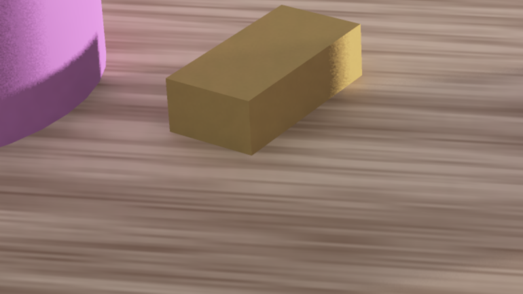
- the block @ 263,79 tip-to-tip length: 54 mm.
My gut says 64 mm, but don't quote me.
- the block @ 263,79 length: 54 mm.
